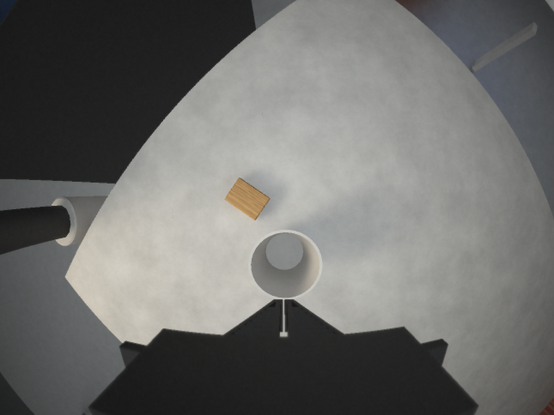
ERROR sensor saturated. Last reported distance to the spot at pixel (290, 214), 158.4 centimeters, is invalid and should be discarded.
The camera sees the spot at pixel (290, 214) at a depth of 33.9 centimeters.
